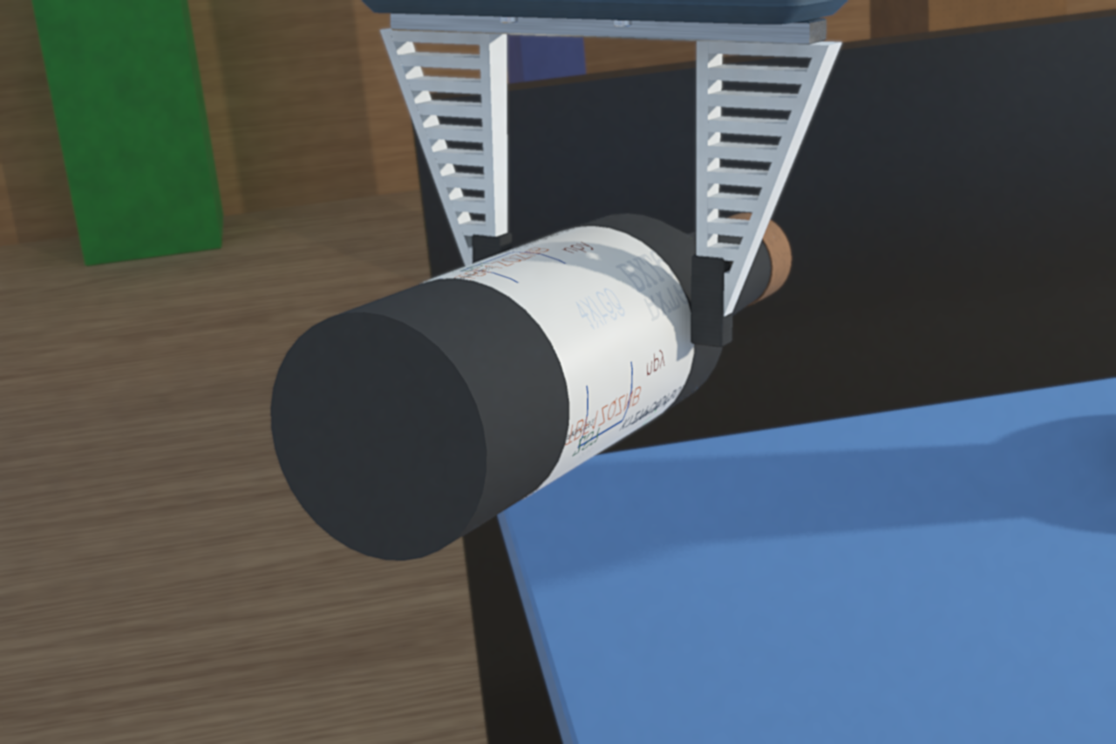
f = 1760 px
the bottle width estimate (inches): 2.3
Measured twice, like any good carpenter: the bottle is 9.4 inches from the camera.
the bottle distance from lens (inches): 9.4
